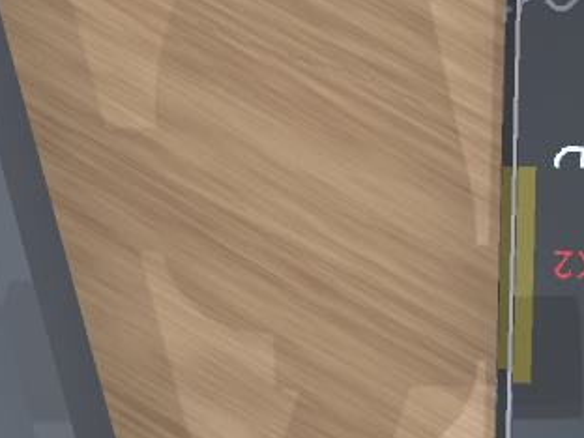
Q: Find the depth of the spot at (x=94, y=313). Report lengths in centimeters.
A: Estimated at 16 cm.
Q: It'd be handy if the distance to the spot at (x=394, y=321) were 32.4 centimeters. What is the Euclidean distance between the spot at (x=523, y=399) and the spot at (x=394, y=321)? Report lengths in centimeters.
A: About 2.2 cm, straight-line.
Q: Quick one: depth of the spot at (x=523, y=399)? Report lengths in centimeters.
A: About 15.1 cm from the camera.
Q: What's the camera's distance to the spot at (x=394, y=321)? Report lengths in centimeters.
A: Depth: 16.1 cm.
